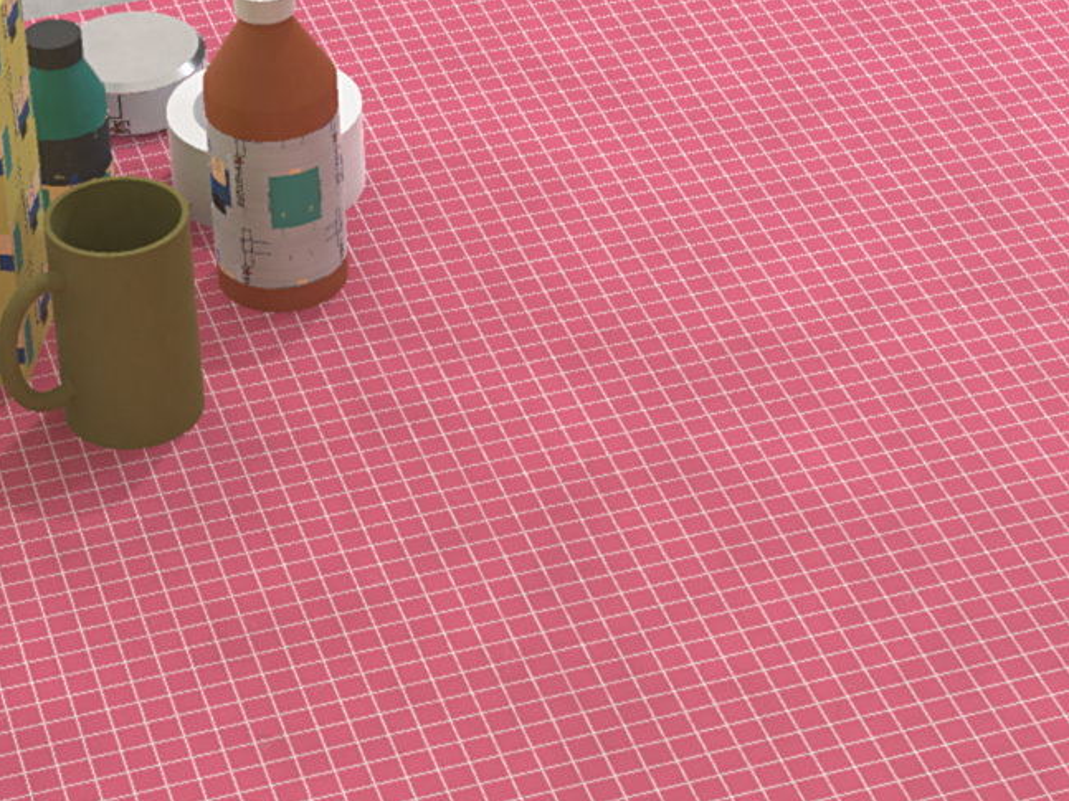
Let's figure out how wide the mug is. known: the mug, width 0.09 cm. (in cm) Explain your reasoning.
0.09 cm can't be right, so I'll go by the picture.
Depth ≈ 163.3 cm
Opposite edges: (0, 323), (195, 307)
Apparent size = √((195 − 0)² + (323 − 307)²) = 196 px
Focal length ≈ 3480 px
True size = depth × apparent size / focal length = 163.3 × 196 / 3480 = 9.2 cm
